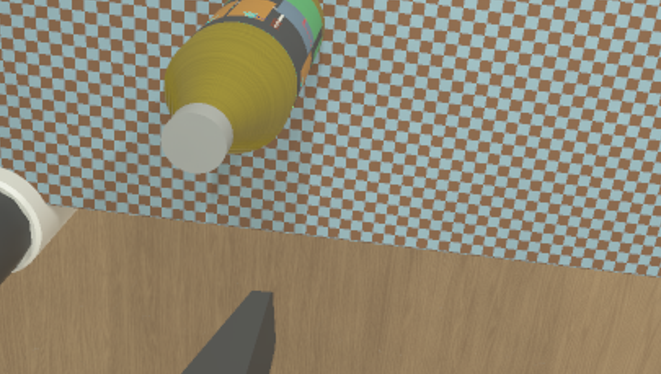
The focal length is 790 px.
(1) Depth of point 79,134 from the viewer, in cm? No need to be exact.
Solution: 62 cm
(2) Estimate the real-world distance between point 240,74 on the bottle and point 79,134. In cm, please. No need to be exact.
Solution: 27 cm
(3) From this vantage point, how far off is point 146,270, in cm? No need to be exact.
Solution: 155 cm
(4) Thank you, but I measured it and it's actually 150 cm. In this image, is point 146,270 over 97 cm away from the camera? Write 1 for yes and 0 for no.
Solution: 1
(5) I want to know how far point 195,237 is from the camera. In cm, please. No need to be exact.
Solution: 146 cm
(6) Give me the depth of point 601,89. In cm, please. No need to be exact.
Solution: 53 cm
